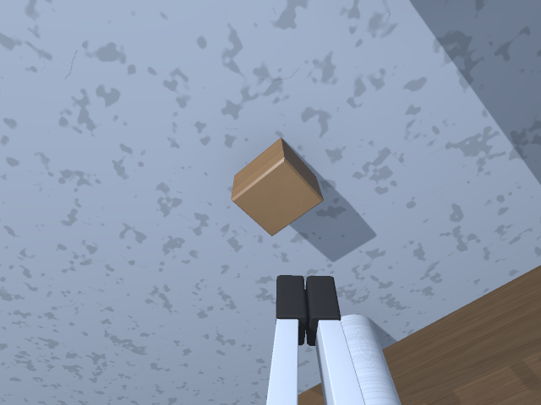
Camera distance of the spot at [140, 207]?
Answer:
Around 19.2 centimetres.
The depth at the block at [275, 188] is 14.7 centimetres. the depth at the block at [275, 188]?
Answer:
14.7 centimetres.
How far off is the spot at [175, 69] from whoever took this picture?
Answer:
Around 14.3 centimetres.
